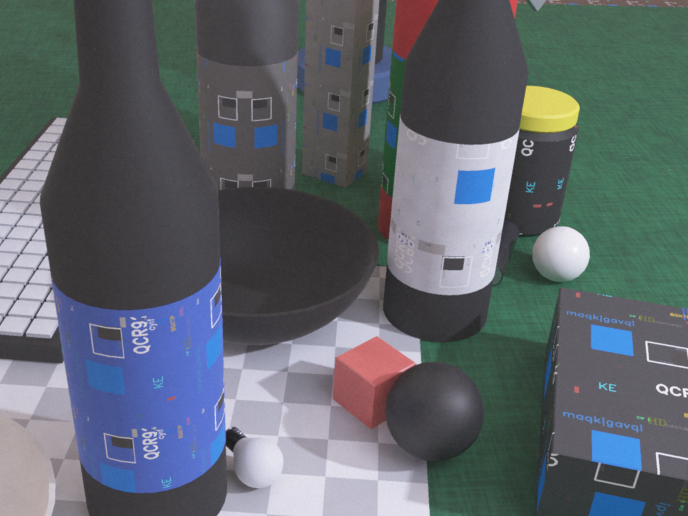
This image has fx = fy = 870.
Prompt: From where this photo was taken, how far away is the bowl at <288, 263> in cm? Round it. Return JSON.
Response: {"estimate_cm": 66}

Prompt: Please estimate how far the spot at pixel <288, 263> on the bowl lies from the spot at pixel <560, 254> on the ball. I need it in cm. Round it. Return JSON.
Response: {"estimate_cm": 20}

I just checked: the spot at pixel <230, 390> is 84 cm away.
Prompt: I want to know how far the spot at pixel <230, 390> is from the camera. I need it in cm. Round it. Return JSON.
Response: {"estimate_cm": 84}

